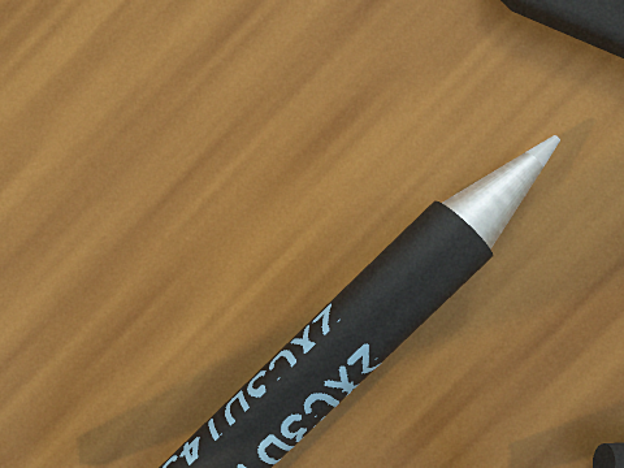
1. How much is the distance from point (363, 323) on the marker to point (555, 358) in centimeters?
3.9 cm
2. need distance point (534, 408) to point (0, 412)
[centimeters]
9.8 cm
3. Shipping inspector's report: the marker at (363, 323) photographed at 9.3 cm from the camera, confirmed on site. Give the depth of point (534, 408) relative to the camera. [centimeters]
10.8 cm
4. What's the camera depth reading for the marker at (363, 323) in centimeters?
9.3 cm
